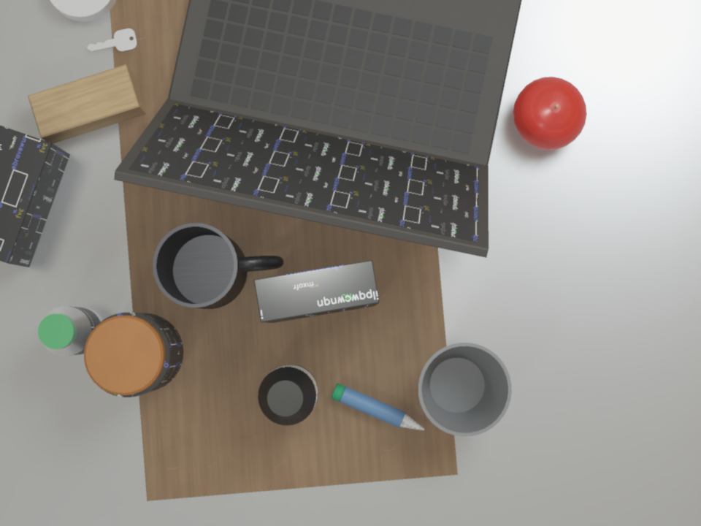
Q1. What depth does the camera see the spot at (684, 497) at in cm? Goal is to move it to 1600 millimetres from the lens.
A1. ~117.4 centimeters

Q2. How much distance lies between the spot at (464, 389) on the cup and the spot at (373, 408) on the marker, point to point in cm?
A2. ~8.7 centimeters

